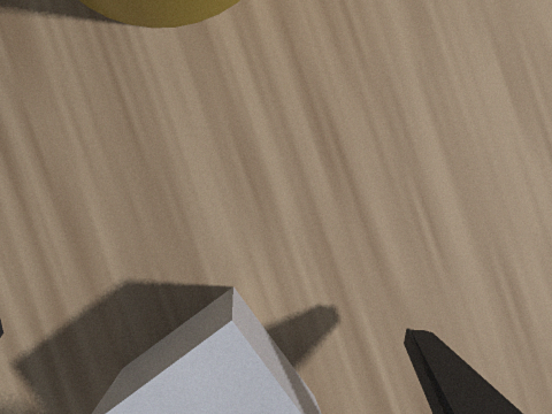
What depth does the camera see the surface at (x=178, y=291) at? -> around 13.4 cm
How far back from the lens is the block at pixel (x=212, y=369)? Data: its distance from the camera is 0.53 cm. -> About 9.7 cm, going by the photo. Is 0.53 cm a typo?
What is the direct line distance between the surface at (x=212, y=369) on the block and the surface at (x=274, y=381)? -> around 1.3 cm
